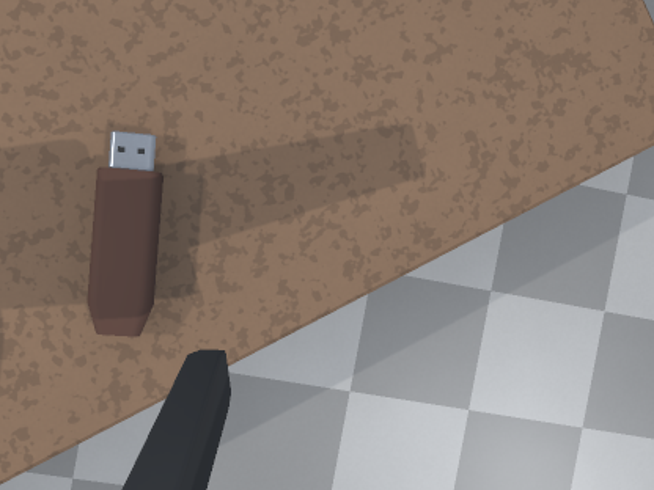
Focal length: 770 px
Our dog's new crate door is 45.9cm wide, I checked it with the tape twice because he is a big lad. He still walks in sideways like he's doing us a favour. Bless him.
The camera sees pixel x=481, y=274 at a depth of 18.3cm.
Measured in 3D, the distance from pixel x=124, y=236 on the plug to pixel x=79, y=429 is 4cm.
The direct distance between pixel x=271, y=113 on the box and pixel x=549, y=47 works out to 5.9cm.
